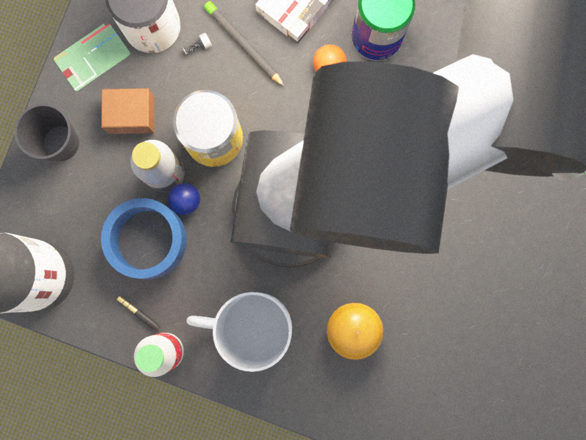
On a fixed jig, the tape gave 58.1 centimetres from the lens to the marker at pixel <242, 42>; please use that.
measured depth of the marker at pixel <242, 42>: 58.1 centimetres
